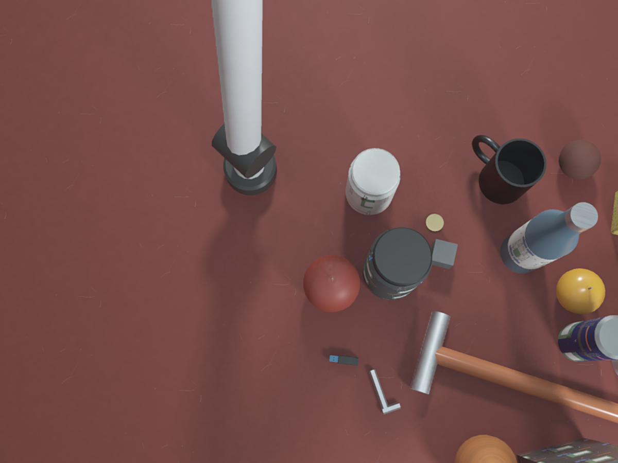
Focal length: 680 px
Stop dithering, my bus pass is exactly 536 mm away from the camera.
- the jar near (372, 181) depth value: 880 mm
